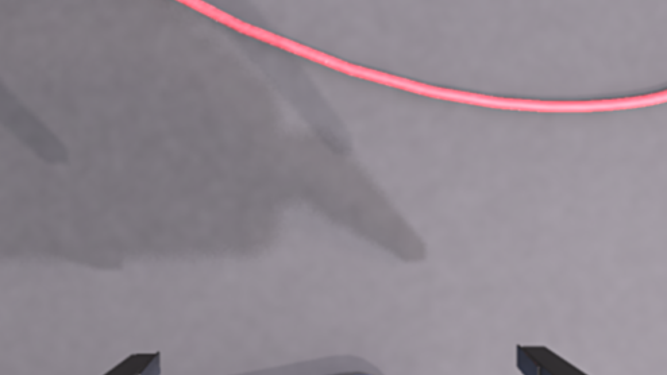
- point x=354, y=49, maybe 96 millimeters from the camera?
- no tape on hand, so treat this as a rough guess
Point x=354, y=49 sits 230 millimeters from the camera.
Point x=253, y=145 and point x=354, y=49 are 56 millimeters apart.
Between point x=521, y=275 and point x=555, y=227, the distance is 24 millimeters.
